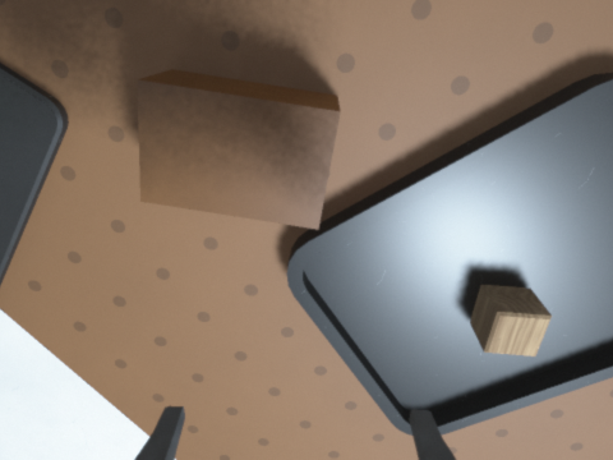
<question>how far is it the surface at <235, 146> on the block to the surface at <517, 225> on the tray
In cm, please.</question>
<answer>The segment joining the surface at <235, 146> on the block and the surface at <517, 225> on the tray has a length of 14.1 cm.</answer>
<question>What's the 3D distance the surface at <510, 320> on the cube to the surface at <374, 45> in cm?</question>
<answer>Measured in 3D, the distance from the surface at <510, 320> on the cube to the surface at <374, 45> is 14 cm.</answer>
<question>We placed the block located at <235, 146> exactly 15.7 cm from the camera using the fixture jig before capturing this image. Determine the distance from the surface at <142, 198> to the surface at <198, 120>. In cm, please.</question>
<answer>Going straight from the surface at <142, 198> to the surface at <198, 120> covers 4.2 cm.</answer>
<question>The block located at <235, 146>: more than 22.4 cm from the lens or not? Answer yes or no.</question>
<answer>no</answer>
